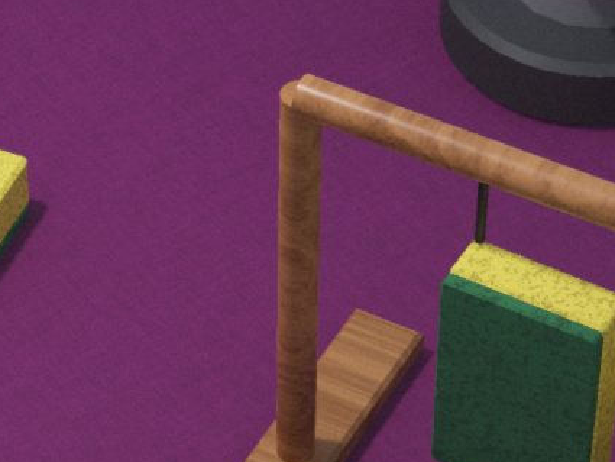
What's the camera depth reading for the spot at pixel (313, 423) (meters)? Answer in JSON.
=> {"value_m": 1.306}
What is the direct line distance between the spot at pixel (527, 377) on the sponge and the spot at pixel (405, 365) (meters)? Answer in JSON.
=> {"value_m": 0.173}
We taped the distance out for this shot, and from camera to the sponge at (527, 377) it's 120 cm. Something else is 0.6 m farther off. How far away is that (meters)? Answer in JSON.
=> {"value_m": 1.8}
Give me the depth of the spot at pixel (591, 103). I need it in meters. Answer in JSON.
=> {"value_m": 1.467}
